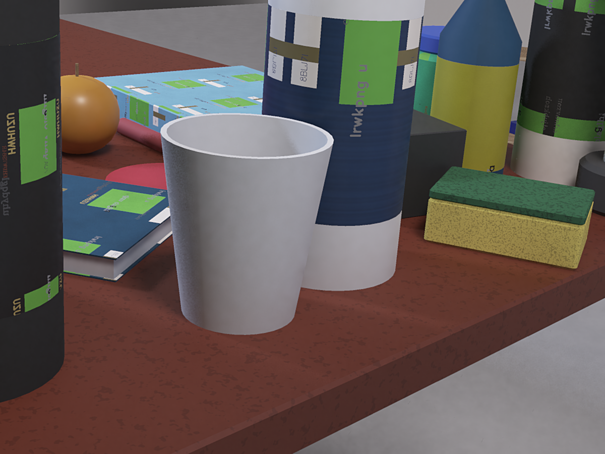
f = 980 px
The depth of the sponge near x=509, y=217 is 25 inches.
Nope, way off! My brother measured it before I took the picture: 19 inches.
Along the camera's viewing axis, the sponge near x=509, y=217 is 19 inches out.
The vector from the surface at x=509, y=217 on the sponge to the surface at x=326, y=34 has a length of 6 inches.
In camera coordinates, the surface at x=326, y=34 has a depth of 16 inches.
